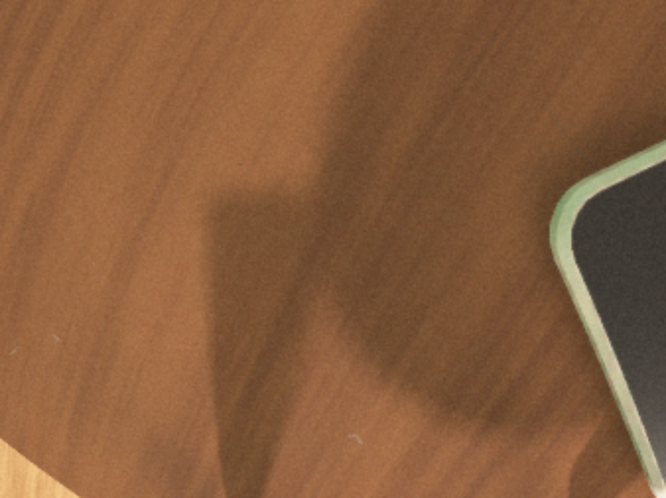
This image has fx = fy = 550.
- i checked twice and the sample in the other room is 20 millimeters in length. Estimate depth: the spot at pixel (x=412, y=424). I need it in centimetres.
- 9.6 cm
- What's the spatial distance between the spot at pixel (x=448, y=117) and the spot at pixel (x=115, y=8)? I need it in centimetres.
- 6.7 cm
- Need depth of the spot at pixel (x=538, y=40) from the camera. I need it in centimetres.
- 8.3 cm
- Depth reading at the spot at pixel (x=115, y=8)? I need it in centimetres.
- 9.5 cm
